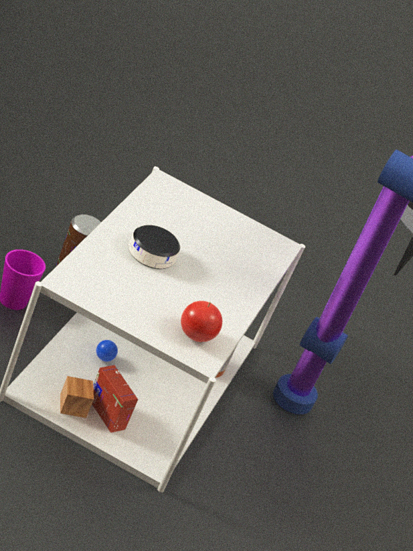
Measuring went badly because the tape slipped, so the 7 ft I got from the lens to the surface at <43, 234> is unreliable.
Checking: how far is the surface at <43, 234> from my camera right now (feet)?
8 ft.

